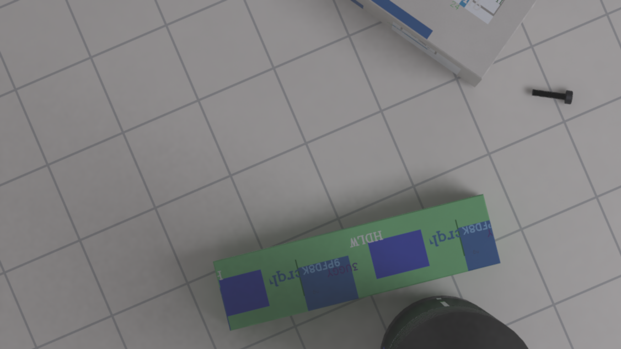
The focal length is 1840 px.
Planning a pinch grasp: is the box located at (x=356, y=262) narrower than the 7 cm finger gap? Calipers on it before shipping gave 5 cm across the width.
yes
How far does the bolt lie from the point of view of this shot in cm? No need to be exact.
132
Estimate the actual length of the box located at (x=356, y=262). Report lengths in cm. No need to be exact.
20
